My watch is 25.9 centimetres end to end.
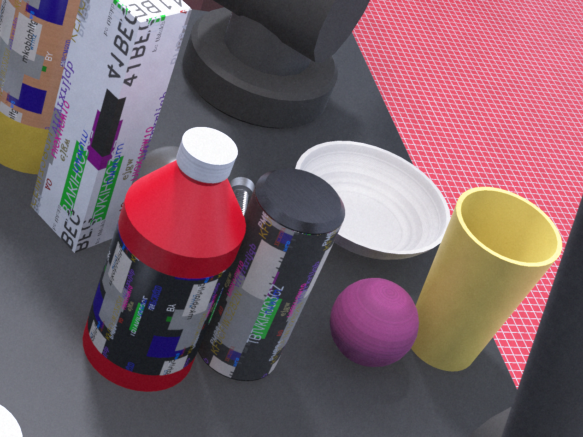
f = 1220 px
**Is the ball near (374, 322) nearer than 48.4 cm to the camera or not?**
nope

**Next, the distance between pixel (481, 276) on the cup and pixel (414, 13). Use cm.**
It comes to 219.9 cm.

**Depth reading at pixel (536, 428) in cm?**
It's 51.5 cm away.

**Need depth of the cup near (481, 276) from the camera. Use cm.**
That's 74.9 cm.

